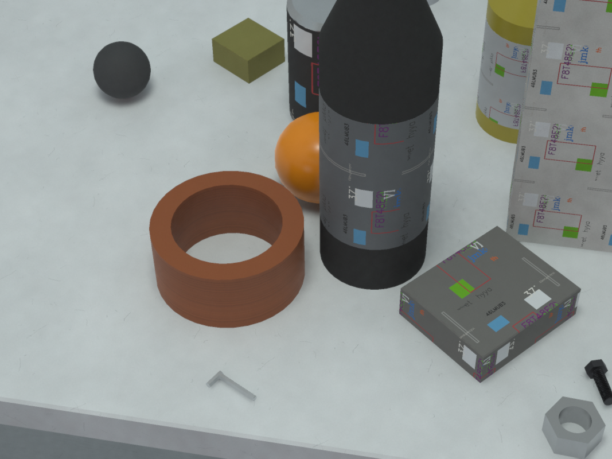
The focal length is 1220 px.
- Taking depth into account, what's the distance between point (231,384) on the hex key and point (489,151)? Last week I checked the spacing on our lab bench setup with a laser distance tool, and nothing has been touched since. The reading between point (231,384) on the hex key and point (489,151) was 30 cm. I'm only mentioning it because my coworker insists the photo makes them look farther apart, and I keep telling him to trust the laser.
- From what you told me, 30 cm.
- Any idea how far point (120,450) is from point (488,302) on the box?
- It comes to 95.6 cm.
